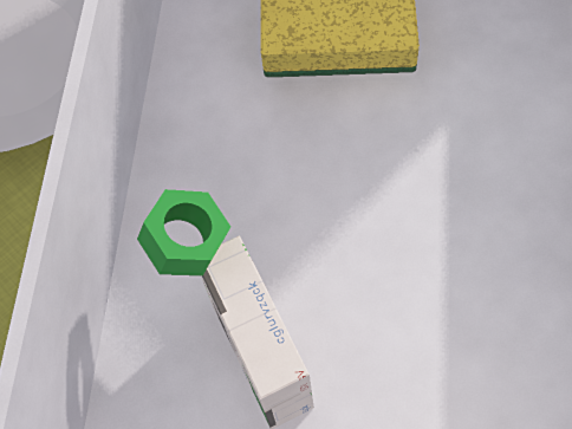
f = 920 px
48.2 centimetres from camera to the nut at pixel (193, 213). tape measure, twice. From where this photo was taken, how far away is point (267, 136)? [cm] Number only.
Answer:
59.4
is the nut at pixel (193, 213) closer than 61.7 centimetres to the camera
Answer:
yes
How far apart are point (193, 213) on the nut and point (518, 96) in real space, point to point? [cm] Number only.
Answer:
24.4
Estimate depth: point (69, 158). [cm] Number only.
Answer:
46.9
